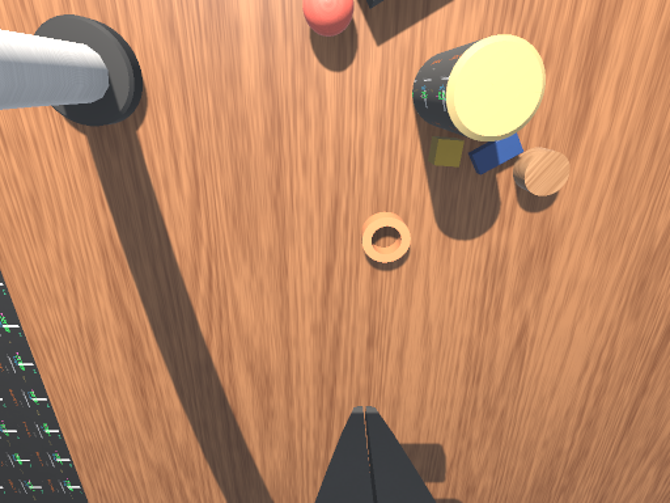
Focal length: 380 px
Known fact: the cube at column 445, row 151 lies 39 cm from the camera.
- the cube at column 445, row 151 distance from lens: 39 cm.
